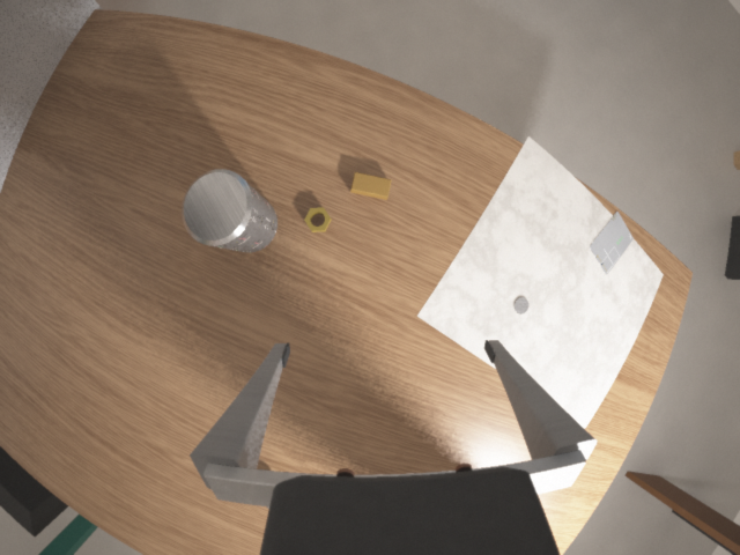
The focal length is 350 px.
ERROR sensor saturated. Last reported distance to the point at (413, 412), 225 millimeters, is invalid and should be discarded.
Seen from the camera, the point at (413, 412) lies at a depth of 405 millimeters.
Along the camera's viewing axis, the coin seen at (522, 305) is 412 millimeters out.
